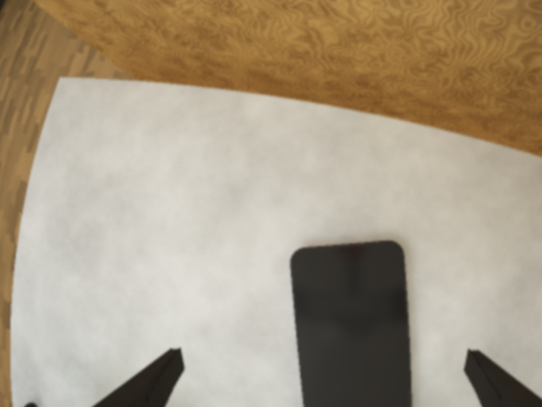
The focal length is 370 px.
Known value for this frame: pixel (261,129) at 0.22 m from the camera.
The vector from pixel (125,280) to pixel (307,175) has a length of 0.138 m.
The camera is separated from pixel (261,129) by 0.22 m.
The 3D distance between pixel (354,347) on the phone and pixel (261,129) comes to 0.139 m.
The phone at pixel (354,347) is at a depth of 0.187 m.
